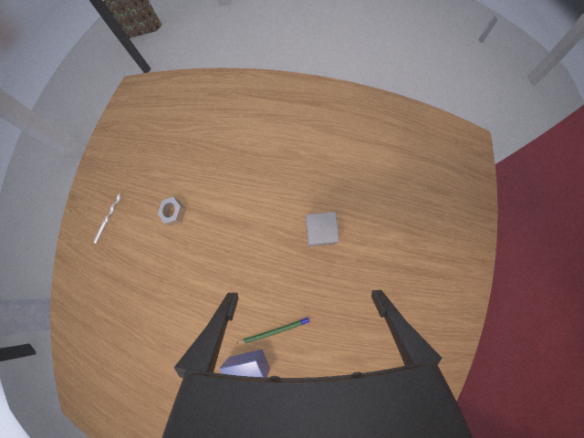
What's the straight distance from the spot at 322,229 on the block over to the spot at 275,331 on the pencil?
Around 15.8 cm
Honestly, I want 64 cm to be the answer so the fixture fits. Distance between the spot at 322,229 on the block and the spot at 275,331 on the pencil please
Around 15.8 cm
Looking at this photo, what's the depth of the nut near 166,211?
Around 34.1 cm
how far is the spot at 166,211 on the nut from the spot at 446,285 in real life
Around 46.6 cm
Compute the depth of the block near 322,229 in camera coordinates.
Around 29.2 cm
